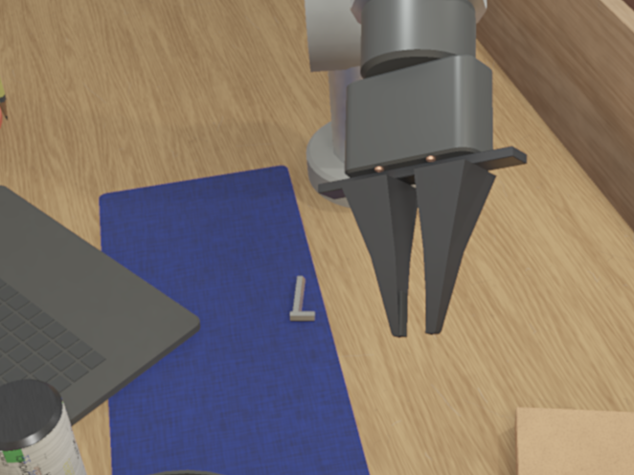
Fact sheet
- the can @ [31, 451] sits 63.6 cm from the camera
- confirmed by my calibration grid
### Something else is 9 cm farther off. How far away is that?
72.6 cm

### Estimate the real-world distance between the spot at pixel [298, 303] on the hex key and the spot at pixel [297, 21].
43.4 cm

